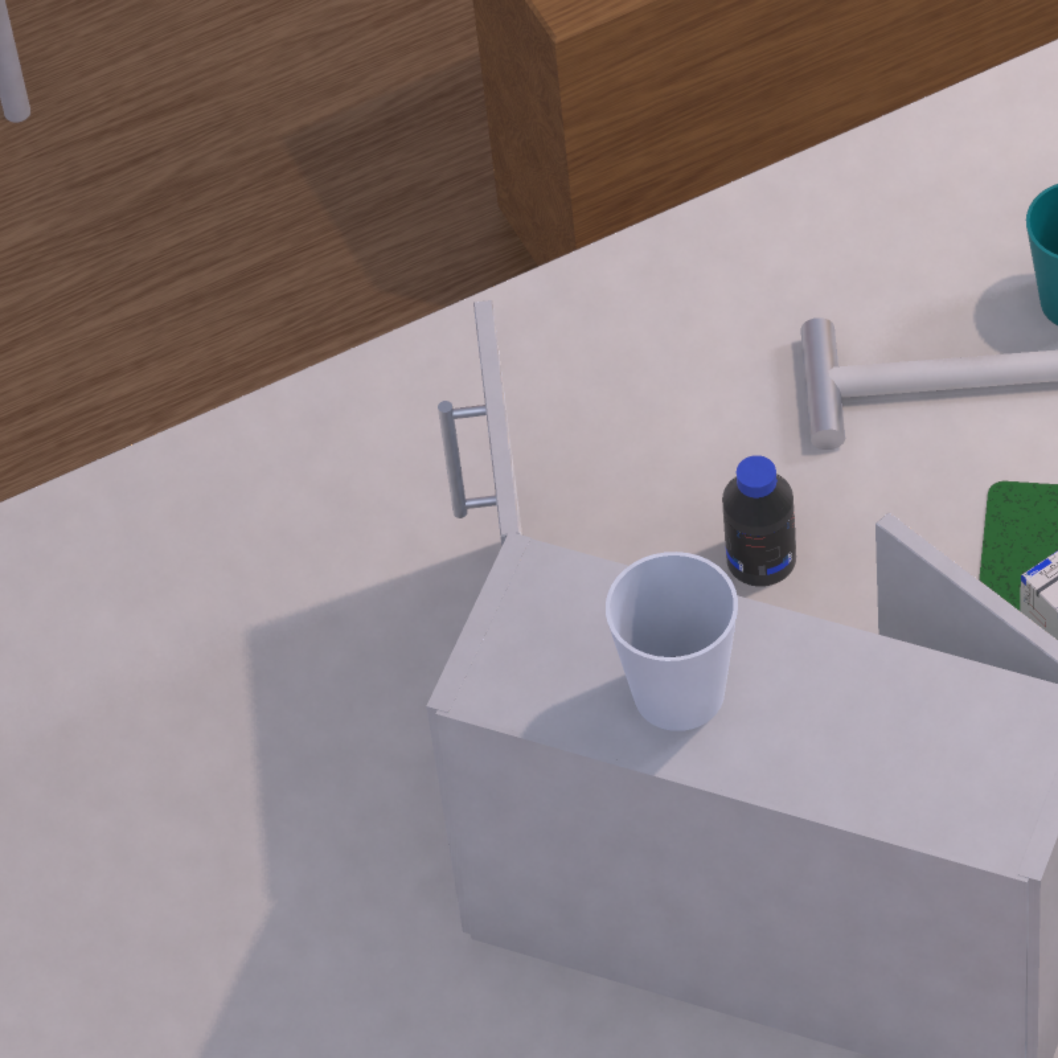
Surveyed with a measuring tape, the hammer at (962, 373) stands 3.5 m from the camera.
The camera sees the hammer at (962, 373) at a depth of 3.5 m.
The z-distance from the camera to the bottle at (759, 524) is 3.37 m.
